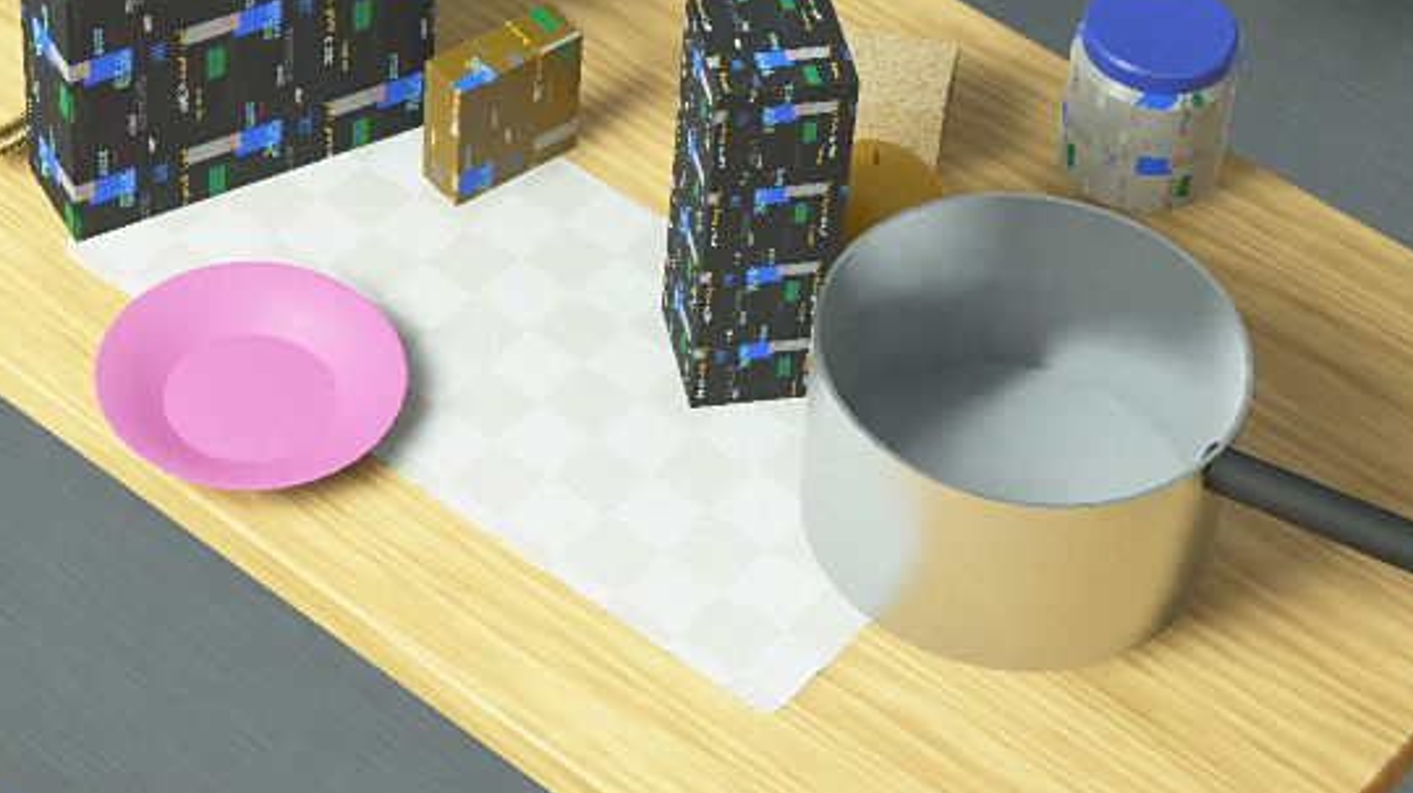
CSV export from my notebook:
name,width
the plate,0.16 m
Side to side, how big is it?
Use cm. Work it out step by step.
Real size = 16.0 cm (from the question)
Answer: 16.0 cm
